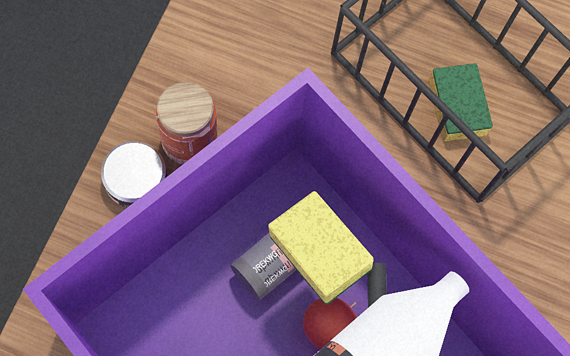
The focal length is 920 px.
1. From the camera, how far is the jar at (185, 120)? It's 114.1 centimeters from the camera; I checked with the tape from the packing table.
114.1 centimeters.
